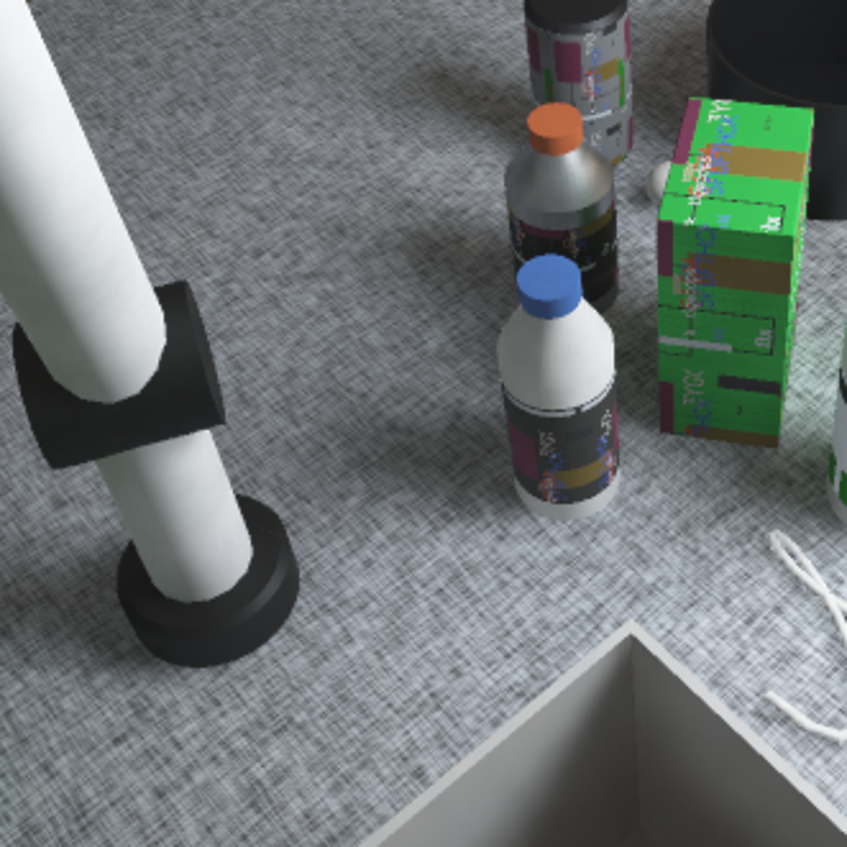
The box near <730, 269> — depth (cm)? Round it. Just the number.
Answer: 70
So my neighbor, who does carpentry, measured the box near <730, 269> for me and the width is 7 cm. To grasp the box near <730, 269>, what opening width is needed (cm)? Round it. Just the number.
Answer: 7
